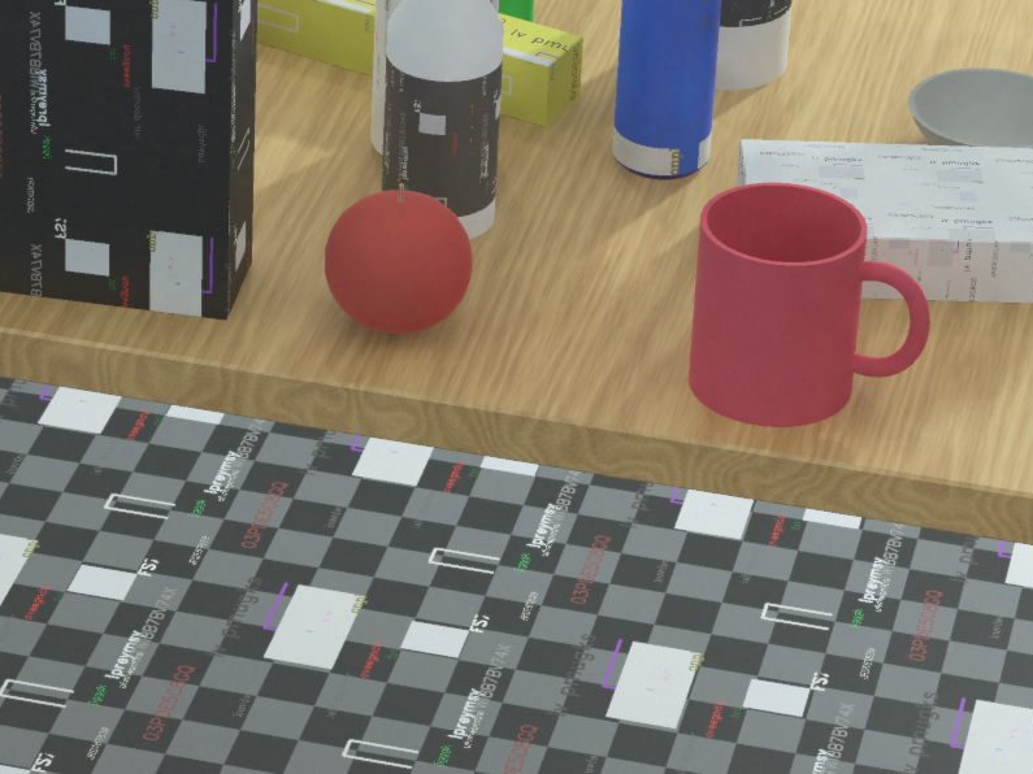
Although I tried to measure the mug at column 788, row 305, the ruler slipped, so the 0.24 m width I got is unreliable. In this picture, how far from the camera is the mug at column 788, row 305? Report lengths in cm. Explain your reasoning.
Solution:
True span ≈ 11.6 cm
Endpoints: (694, 298), (930, 316)
Apparent span = √((930 - 694)² + (316 - 298)²) = 237 px
Focal length ≈ 4640 px
Distance = focal length × true span / apparent span = 4640 × 11.6 / 237 = 227.1 cm
